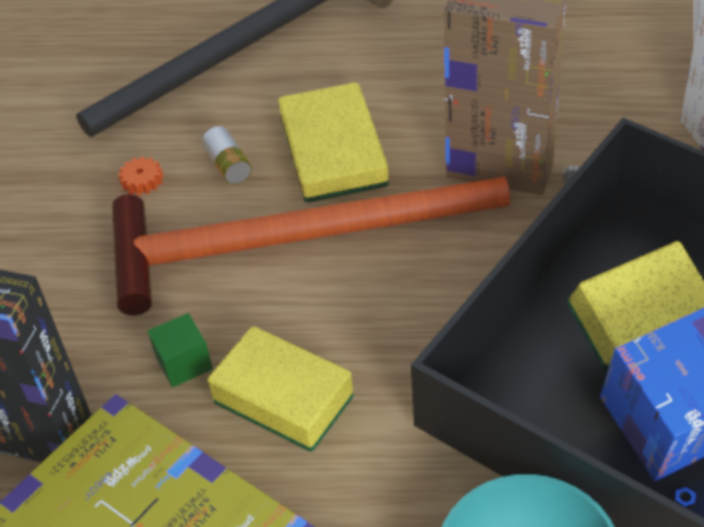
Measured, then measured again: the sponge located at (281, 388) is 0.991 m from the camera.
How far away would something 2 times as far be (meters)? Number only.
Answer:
1.982
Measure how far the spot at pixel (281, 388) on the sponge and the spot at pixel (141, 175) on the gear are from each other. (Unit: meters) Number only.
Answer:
0.314
